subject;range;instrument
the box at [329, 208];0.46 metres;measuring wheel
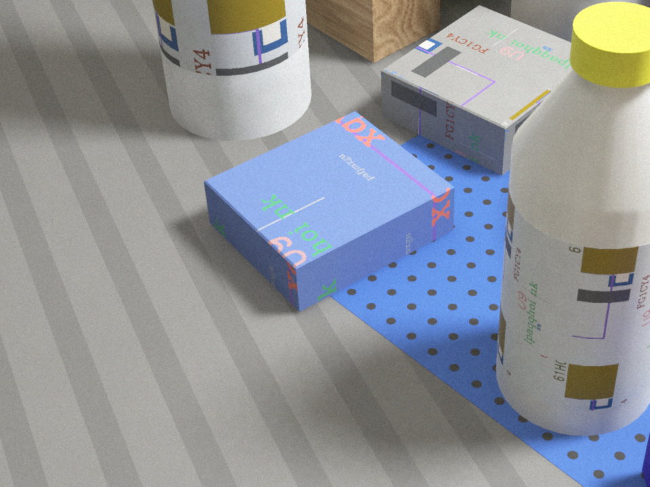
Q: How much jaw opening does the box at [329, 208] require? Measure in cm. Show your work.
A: Distance from the camera ≈ 46.0 cm, as given
Edges: (240, 252), (416, 158)
Size in pixels = √((416 − 240)² + (252 − 158)²) = 200 px
Focal length ≈ 1210 px
Real size = distance from the camera × size in pixels ÷ focal length = 46.0 × 200 ÷ 1210 = 7.6 cm
